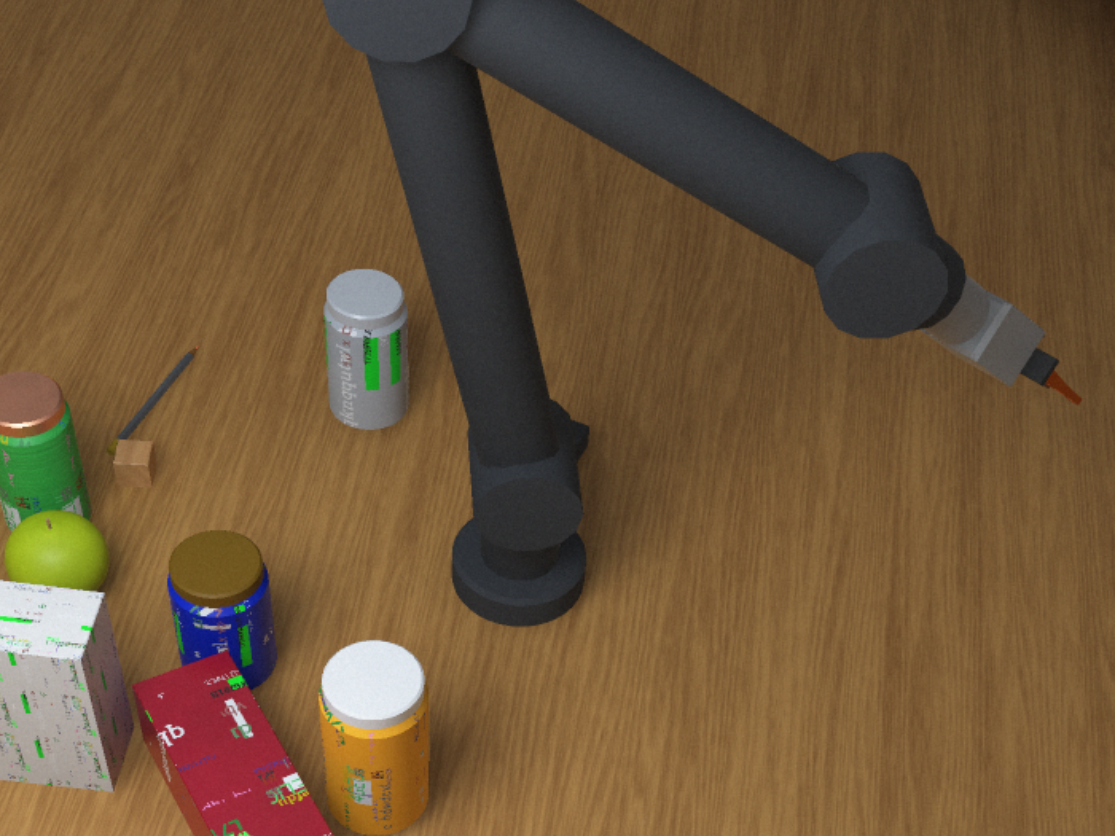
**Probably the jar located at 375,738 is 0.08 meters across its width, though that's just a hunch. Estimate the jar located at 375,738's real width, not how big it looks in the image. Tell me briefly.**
Close to 0.07 meters.

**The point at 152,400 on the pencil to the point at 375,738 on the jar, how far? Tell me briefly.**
approx 0.51 meters

